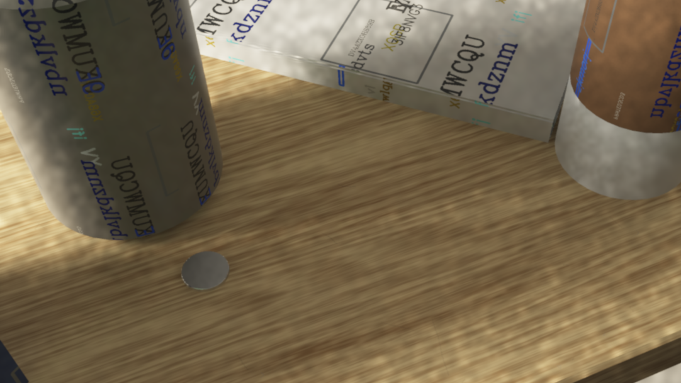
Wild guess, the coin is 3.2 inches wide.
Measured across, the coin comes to 0.7 inches.
